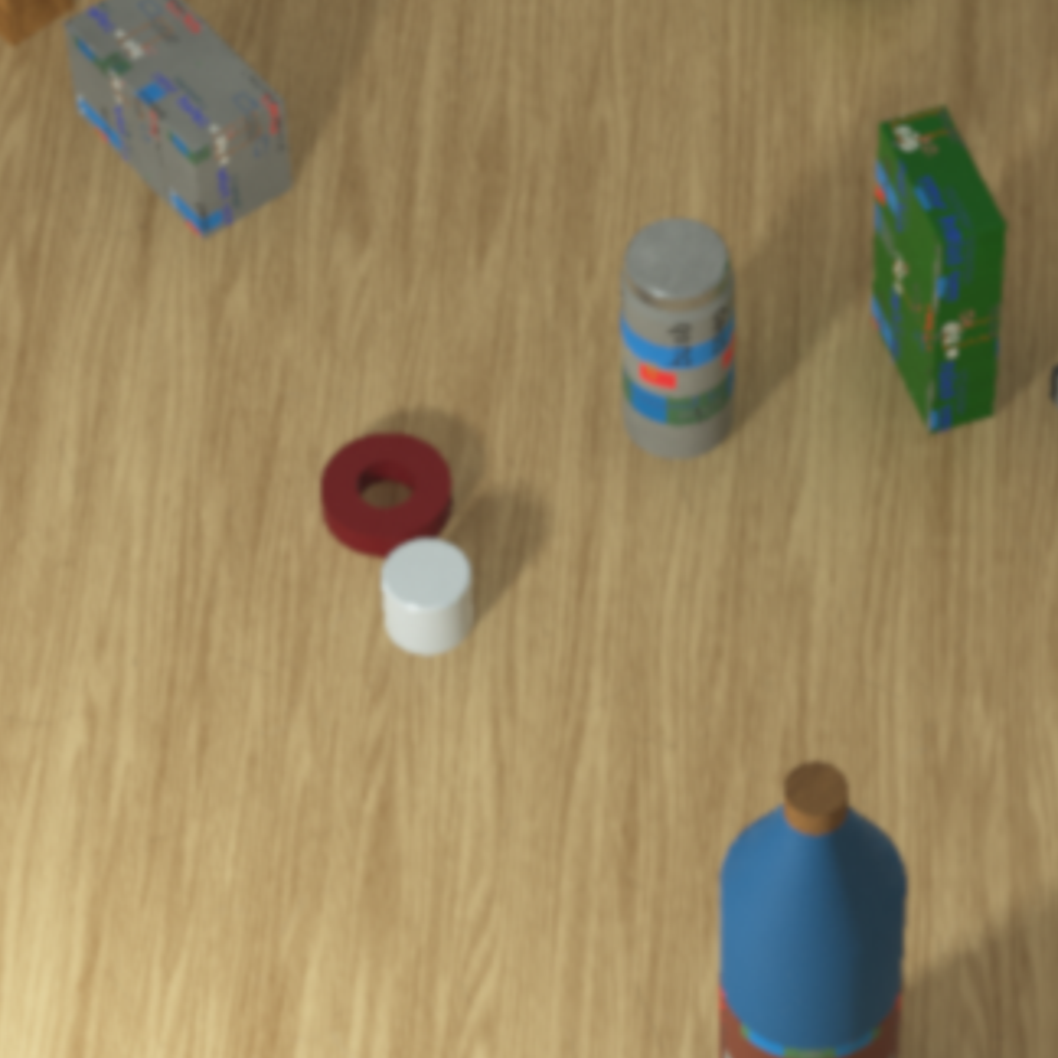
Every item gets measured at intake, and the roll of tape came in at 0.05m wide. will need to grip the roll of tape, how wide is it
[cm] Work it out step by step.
Actual size ~ 5.0 cm (from the question)
There's nothing to calculate: the width is 5.0 cm.
